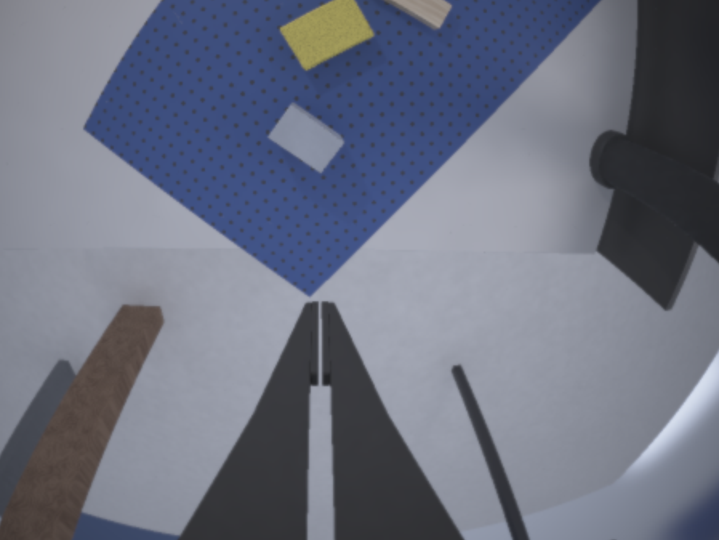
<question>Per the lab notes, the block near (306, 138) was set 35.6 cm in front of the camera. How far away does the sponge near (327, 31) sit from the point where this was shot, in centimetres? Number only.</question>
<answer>32.3</answer>
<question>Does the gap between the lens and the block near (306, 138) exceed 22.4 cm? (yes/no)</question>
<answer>yes</answer>
